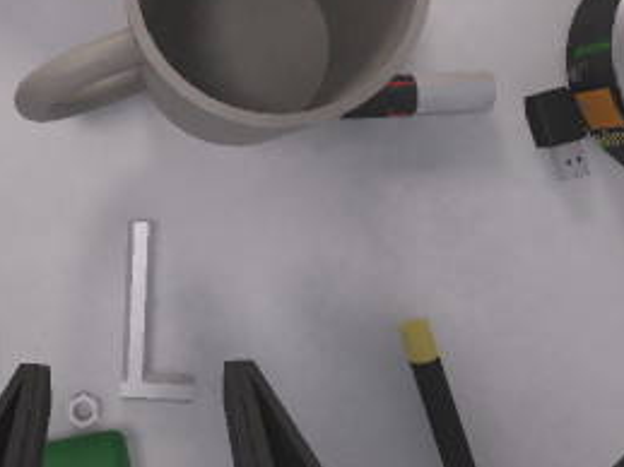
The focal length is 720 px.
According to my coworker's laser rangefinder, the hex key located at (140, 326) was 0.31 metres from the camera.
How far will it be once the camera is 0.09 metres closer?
That comes to 0.22 metres.
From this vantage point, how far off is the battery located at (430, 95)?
The camera is 0.32 metres from the battery located at (430, 95).
